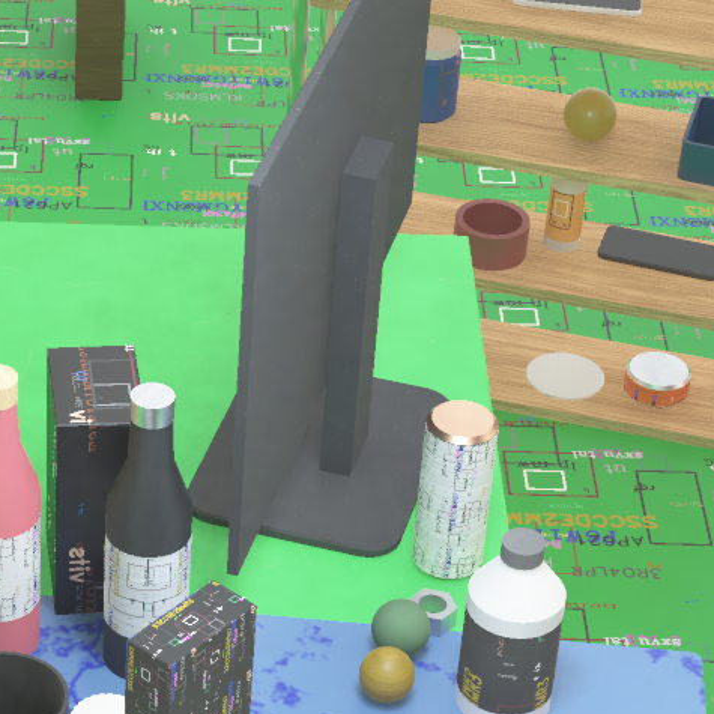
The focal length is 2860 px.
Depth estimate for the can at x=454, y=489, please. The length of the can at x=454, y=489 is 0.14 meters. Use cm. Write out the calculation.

Actual size = 14.0 cm (given)
Edge pixels: (444, 579), (464, 401)
Size in pixels = sqrt((464 - 444)**2 + (579 - 401)**2) = 179 px
Depth = focal length * actual size / size in pixels = 2860 * 14.0 / 179 = 223.7 cm
